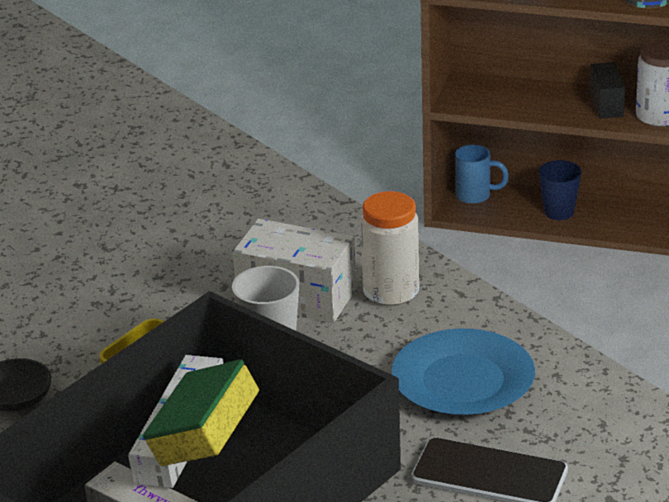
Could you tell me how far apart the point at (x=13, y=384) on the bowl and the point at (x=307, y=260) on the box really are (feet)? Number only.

1.2

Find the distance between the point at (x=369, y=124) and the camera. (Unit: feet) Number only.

14.2

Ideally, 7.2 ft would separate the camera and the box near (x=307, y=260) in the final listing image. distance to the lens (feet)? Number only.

7.9

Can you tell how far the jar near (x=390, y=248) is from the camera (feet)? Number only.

7.9

